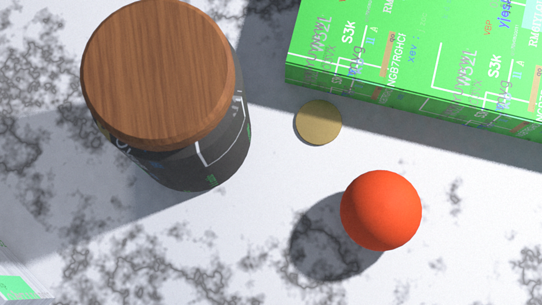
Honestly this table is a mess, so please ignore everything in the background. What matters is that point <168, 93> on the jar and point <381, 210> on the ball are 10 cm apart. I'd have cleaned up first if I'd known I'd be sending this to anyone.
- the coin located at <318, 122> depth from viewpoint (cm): 30
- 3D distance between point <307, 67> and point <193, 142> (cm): 8
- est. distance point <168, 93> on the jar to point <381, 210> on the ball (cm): 10
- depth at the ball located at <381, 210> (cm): 27
